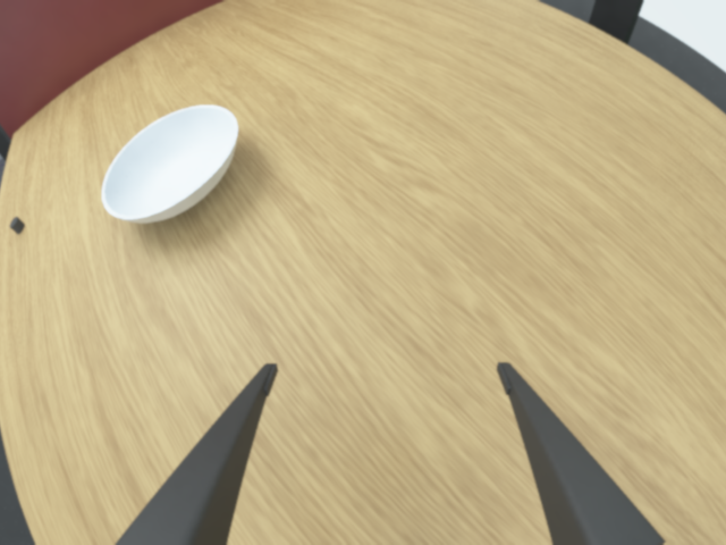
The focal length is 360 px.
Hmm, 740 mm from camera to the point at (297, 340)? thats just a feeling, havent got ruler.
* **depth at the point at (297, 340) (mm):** 219
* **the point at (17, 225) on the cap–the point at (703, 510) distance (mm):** 708
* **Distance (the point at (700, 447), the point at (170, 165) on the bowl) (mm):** 503
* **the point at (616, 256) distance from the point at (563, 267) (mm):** 53
